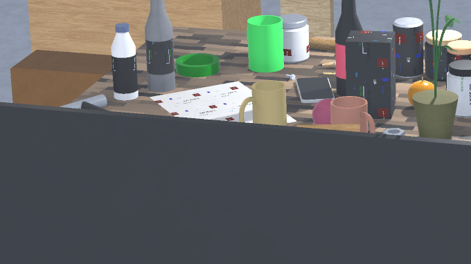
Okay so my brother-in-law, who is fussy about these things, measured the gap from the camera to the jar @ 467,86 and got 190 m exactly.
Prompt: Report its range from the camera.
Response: About 4.22 m, going by the photo. Is 190 m a typo?

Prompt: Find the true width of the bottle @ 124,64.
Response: 0.05 m.

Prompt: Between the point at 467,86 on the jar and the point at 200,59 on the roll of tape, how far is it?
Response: 0.7 m.

